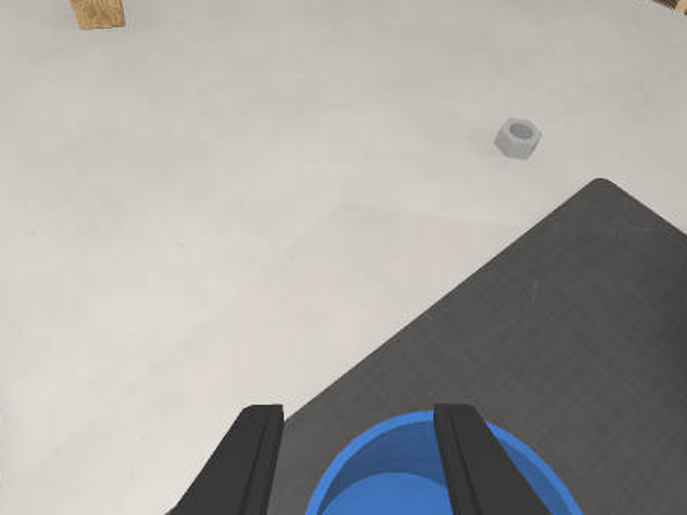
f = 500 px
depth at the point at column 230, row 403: 0.227 metres
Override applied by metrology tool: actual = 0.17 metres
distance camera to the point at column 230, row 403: 0.17 metres
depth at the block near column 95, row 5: 0.274 metres
